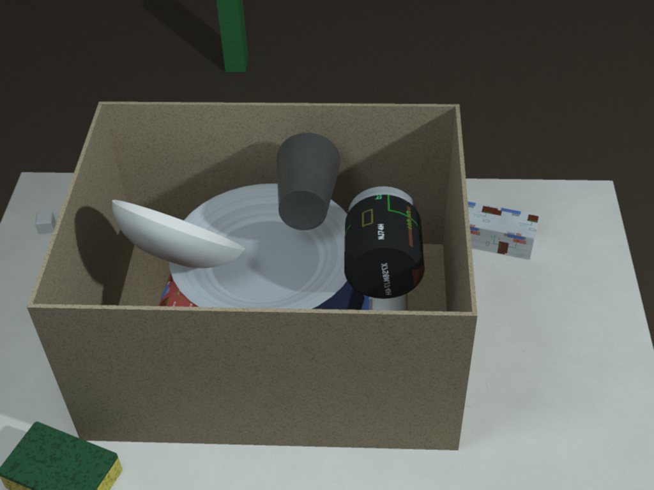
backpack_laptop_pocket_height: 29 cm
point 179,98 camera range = 267 cm.
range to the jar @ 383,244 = 89 cm.
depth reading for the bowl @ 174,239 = 88 cm.
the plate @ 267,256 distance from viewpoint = 101 cm.
